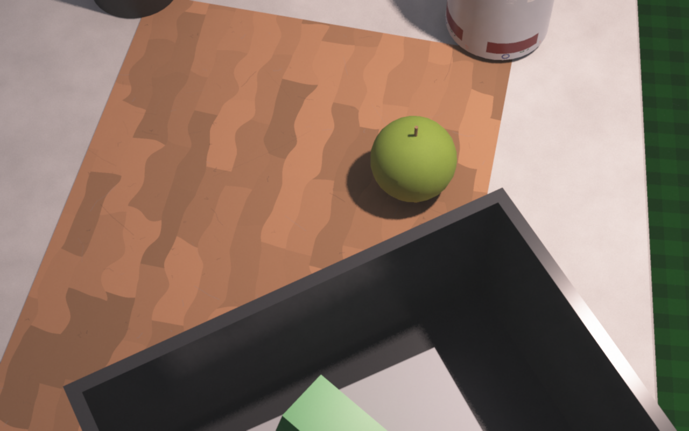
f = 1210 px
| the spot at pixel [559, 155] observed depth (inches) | 36.9 |
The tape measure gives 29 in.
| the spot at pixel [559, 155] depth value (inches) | 29 |
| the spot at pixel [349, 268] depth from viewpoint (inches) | 23 |
